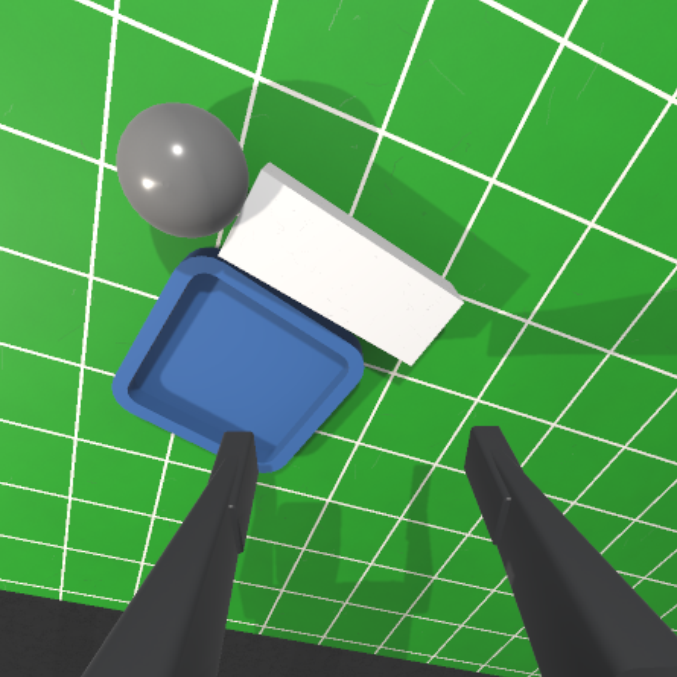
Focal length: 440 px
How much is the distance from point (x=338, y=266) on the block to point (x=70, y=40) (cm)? 11.8 centimeters
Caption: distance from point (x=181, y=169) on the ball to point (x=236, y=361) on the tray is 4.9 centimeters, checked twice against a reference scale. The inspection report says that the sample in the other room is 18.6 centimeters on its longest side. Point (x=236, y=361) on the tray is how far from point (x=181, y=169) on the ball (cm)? Straight line: 4.9 centimeters.
